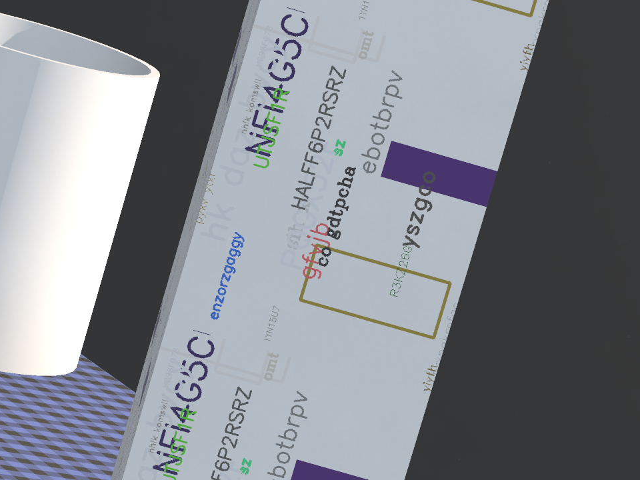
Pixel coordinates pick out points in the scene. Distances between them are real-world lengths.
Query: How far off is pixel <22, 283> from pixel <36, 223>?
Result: 2 cm
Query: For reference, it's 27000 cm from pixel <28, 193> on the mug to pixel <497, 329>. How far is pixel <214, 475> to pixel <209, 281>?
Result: 4.6 cm
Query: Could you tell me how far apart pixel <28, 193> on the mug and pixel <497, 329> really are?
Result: About 230.9 cm, going by the photo. Is 27000 cm a typo?
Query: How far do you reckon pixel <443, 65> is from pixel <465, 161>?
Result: 2.3 cm
